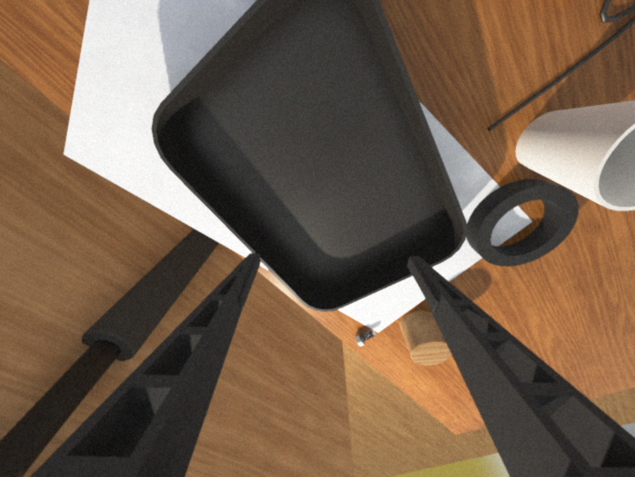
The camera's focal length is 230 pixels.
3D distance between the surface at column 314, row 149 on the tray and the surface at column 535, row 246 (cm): 30.2
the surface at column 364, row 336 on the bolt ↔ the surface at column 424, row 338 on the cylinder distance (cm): 10
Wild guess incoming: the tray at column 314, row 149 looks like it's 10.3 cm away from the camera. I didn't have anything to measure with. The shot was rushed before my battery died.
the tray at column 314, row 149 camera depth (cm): 24.8
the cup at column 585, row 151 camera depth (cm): 17.2
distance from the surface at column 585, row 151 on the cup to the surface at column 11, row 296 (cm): 74.9
